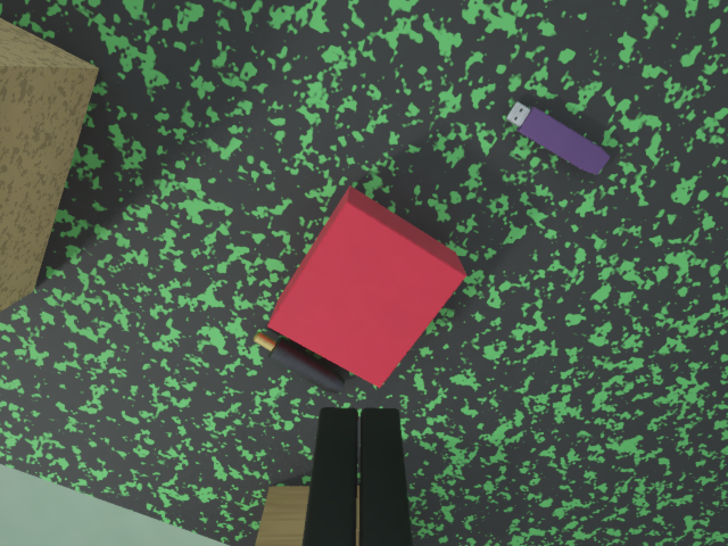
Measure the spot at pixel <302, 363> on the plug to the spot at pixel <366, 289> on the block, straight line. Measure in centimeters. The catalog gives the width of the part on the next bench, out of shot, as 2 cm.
5.9 cm
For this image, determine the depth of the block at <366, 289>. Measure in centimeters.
20.6 cm
